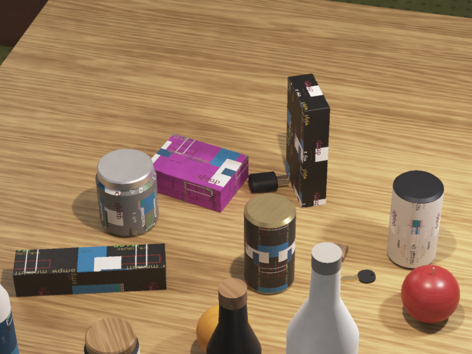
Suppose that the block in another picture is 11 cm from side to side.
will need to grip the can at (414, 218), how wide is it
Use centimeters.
6 cm
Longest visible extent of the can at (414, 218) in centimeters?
13 cm
